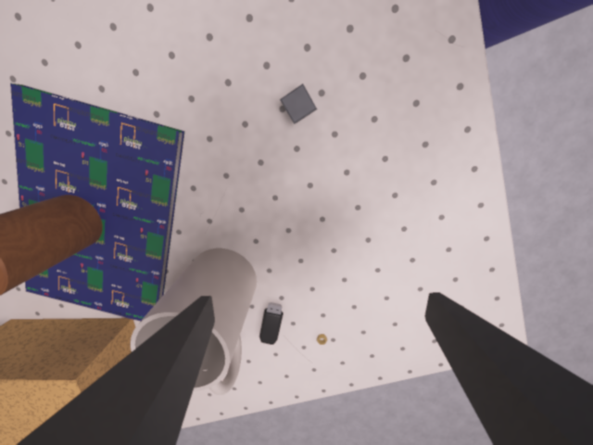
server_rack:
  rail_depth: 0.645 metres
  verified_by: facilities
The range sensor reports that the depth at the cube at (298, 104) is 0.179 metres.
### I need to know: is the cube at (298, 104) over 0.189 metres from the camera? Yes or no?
No

